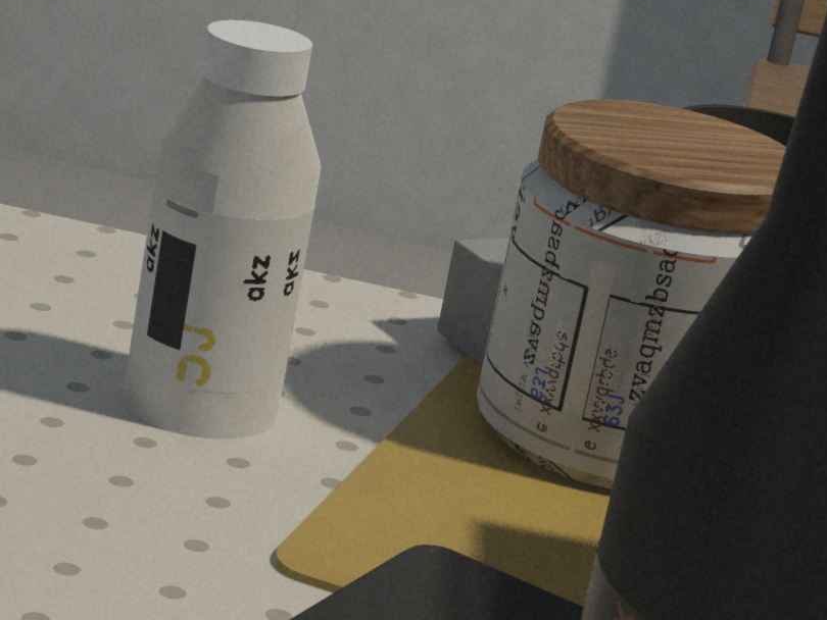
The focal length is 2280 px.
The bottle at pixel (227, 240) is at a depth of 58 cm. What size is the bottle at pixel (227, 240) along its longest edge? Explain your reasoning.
Depth: about 58.0 cm (as stated)
Edge pixels: (196, 435), (261, 22)
Span in the image = sqrt((261 - 196)^2 + (435 - 22)^2) = 418 px
Real span = depth * span in the image / focal length = 58.0 * 418 / 2280 = 10.6 cm
